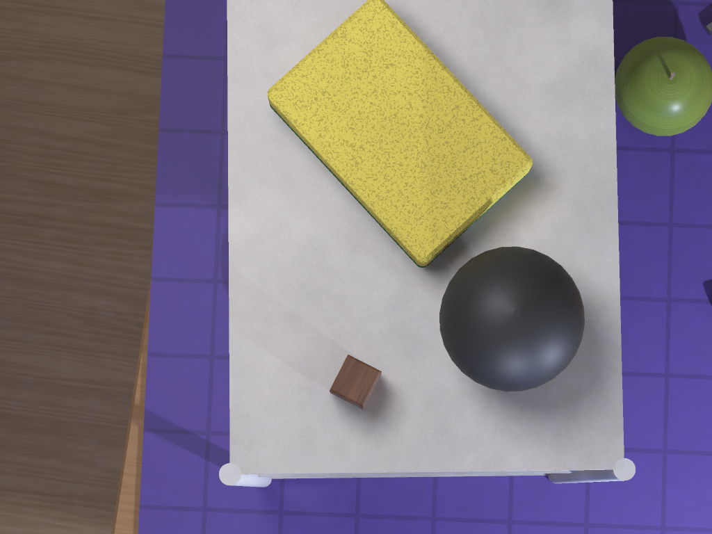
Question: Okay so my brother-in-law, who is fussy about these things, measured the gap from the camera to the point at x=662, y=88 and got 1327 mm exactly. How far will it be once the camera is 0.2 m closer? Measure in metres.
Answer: 1.127 m

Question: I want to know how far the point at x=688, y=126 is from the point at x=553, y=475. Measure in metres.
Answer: 0.232 m

